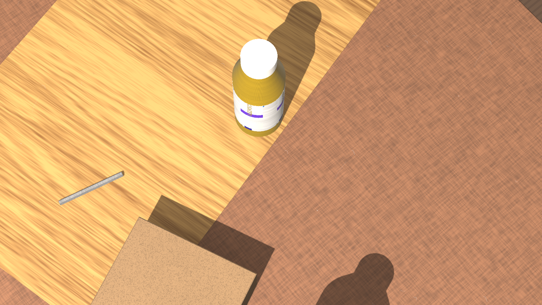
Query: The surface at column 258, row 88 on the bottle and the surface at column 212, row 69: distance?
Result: 13 cm
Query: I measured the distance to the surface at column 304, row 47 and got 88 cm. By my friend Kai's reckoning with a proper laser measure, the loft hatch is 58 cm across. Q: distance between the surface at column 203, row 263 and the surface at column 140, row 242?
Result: 5.6 cm
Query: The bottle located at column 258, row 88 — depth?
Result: 75.4 cm
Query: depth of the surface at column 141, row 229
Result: 77 cm
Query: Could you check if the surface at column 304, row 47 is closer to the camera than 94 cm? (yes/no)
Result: yes
